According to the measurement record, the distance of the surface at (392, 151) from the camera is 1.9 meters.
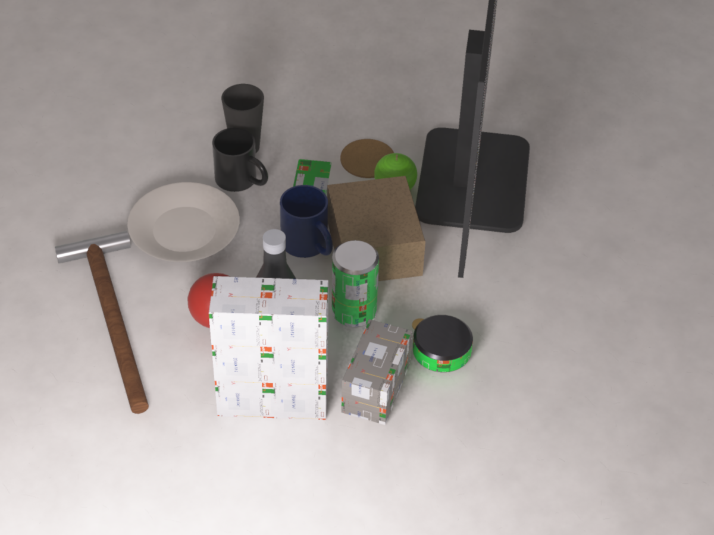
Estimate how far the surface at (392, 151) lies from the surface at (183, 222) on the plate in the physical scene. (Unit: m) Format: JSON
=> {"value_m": 0.29}
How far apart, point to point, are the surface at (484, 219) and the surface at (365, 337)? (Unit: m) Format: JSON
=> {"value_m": 0.28}
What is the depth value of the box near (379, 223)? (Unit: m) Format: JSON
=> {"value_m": 1.73}
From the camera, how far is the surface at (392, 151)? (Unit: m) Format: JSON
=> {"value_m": 1.9}
